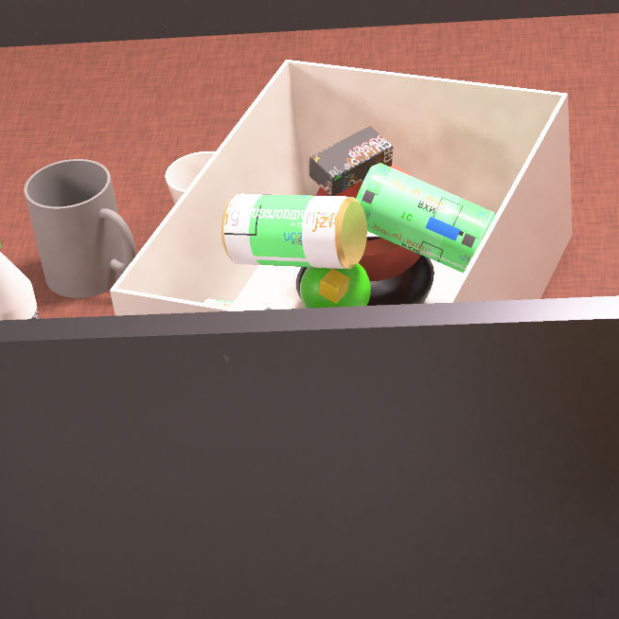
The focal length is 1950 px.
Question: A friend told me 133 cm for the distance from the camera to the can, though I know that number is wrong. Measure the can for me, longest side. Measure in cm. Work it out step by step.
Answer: Depth: about 179.7 cm
Edge pixels: (221, 229), (366, 233)
Size in pixels = sqrt((366 - 221)^2 + (233 - 229)^2) = 145 px
Actual size = depth * size in pixels / focal length = 179.7 * 145 / 1950 = 13.4 cm
